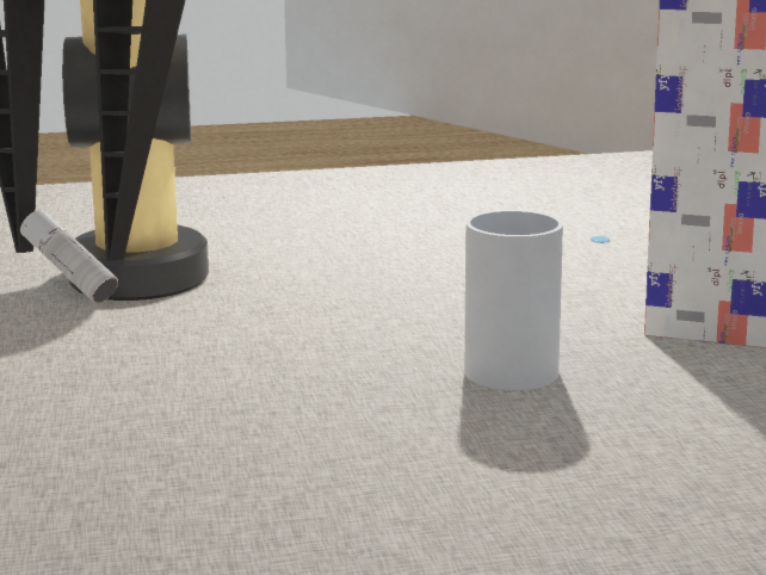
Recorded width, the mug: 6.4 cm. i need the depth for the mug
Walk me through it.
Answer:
Real size ≈ 6.4 cm (given)
Opposite edges: (466, 299), (560, 300)
Apparent size = √((560 - 466)² + (300 - 299)²) = 94 px
Focal length ≈ 1340 px
Depth = focal length × real size / apparent size = 1340 × 6.4 / 94 = 91.2 cm
